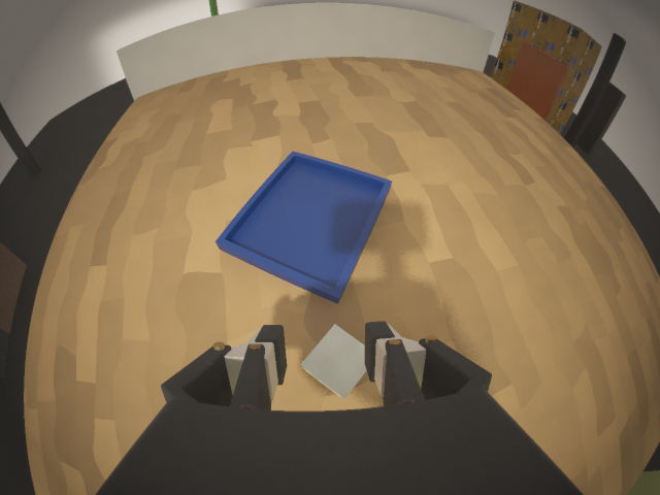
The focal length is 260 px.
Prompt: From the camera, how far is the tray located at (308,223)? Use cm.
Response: Measured from the camera, the tray located at (308,223) is 22.8 cm away.

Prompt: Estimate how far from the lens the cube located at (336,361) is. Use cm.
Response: The range from the camera to the cube located at (336,361) is 13.9 cm.

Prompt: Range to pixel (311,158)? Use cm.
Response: The z-distance from the camera to pixel (311,158) is 26.5 cm.

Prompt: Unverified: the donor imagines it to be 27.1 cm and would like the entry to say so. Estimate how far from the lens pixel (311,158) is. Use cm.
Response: Pixel (311,158) has a depth from the camera of 26.5 cm.

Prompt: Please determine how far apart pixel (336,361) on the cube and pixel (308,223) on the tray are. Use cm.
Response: The segment joining pixel (336,361) on the cube and pixel (308,223) on the tray has a length of 12.6 cm.

